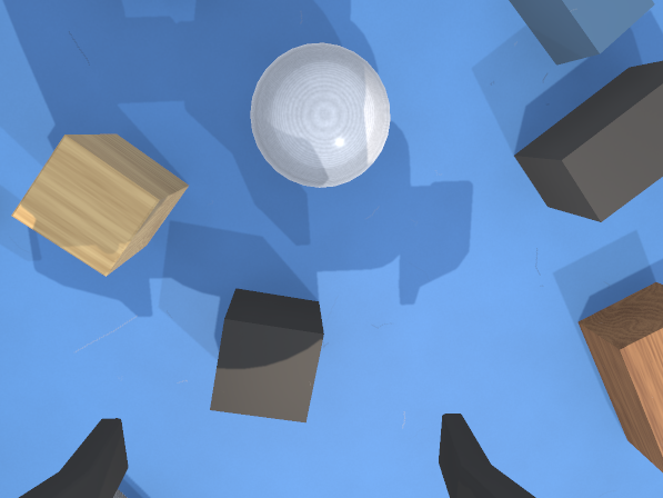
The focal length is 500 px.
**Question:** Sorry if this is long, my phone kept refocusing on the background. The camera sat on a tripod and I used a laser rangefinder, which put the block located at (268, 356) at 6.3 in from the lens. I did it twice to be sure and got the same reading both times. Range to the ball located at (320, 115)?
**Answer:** around 5.3 in

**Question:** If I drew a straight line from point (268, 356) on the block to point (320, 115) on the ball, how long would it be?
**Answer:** around 3 in

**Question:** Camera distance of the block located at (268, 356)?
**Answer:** 6.3 in

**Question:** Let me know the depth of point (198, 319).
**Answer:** around 7.4 in

